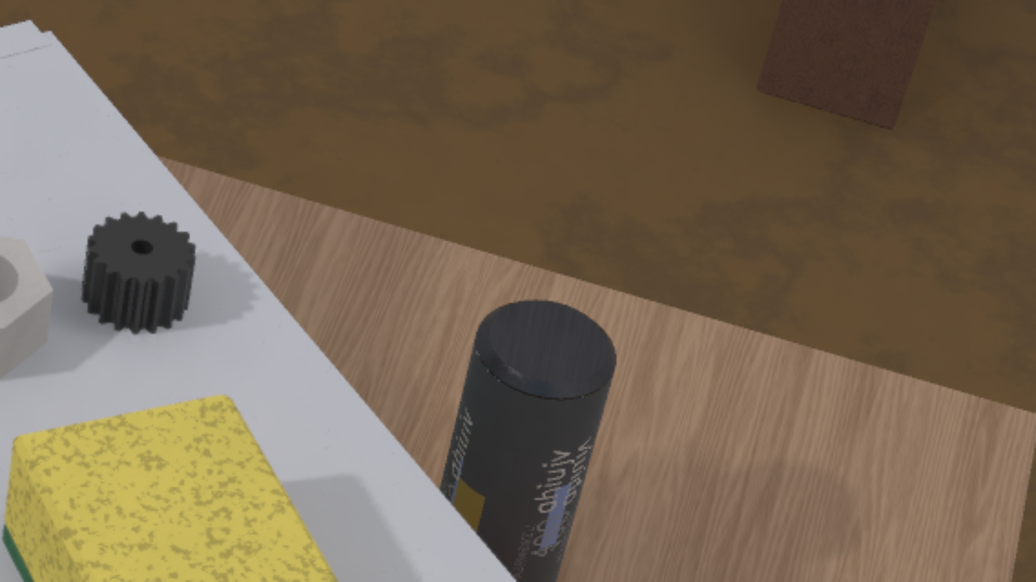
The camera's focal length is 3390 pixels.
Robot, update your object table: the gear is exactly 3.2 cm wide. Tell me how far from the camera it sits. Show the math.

Real size ≈ 3.2 cm (from the question)
Edges: (84, 266), (193, 279)
Size in the image = sqrt((193 - 84)^2 + (279 - 266)^2) = 110 px
Distance = focal length * real size / size in the image = 3390 * 3.2 / 110 = 98.6 cm
